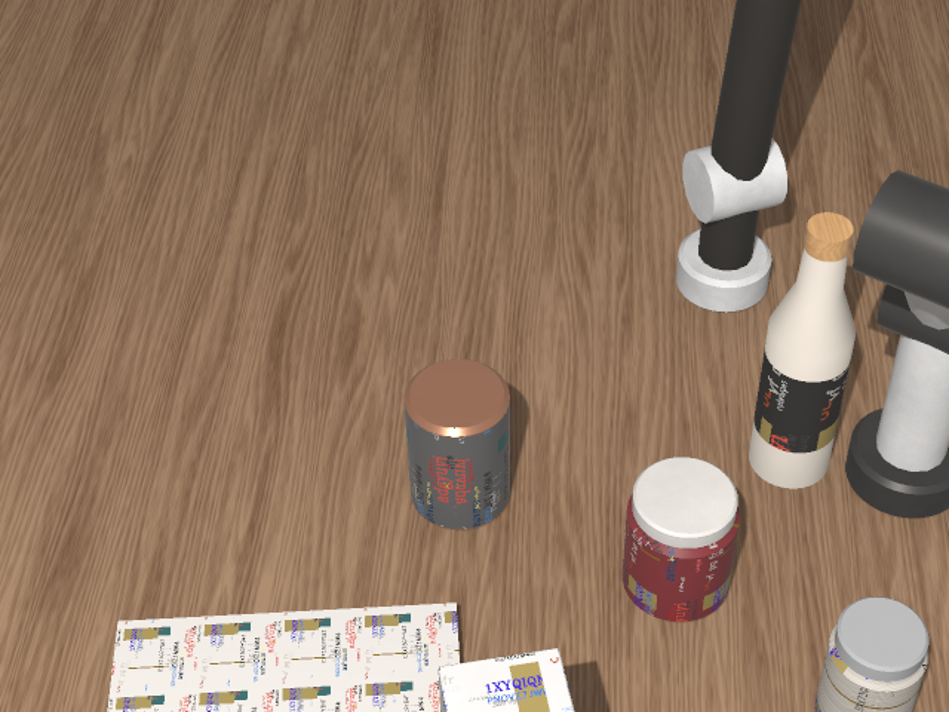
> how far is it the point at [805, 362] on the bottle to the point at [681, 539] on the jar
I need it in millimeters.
157 millimeters.
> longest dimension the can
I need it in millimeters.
125 millimeters.
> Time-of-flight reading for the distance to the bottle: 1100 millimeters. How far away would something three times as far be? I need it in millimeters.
3300 millimeters.
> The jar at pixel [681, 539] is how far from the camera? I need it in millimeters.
1047 millimeters.
